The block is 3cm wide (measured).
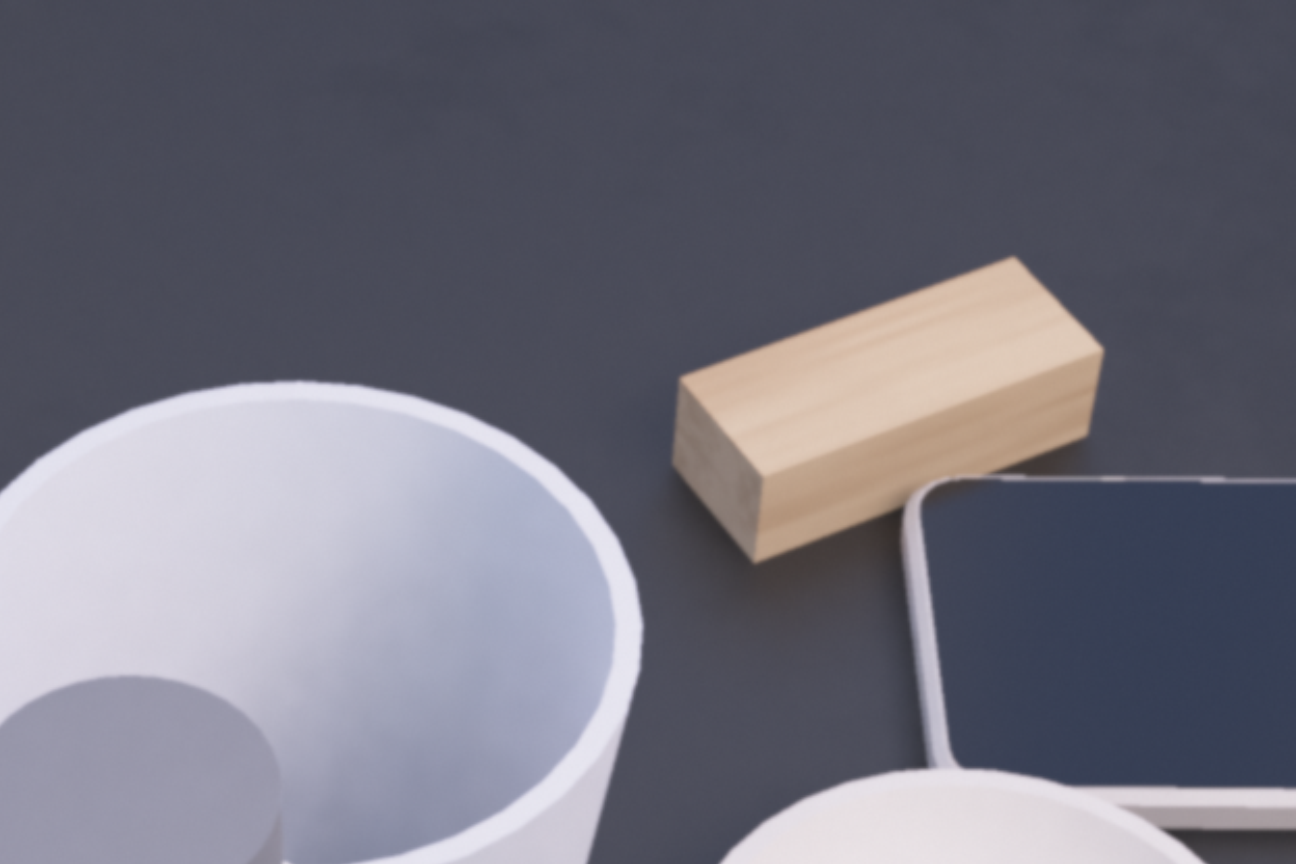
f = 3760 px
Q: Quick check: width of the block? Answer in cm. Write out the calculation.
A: True span ~ 3.0 cm (given)
There's nothing to calculate: the width is 3.0 cm.
